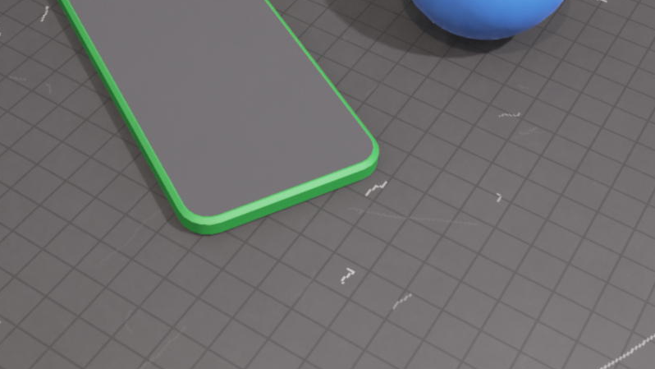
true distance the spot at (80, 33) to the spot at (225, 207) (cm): 10
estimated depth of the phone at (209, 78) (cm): 35
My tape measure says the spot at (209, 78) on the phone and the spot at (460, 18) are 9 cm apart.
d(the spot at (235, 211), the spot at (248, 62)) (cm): 7
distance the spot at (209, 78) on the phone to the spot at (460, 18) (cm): 9
